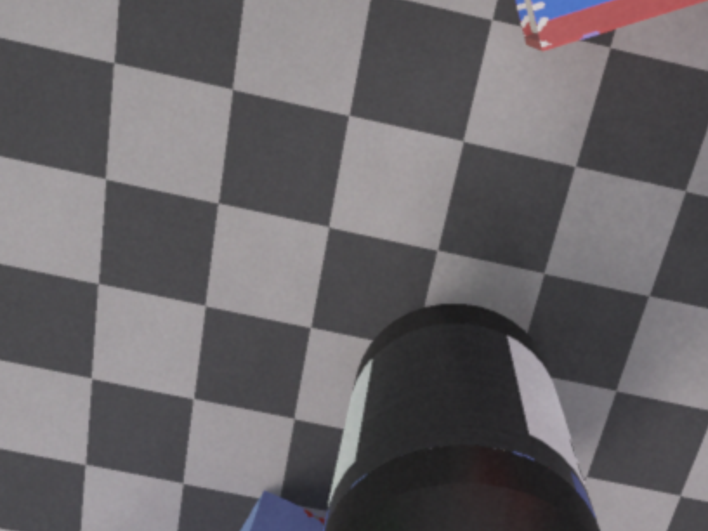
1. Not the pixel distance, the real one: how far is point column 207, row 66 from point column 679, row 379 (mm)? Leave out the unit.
152
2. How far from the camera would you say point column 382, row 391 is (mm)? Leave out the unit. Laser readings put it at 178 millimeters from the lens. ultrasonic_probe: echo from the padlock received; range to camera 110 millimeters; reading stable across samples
178
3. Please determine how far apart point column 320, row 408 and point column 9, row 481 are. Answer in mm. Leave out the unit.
100
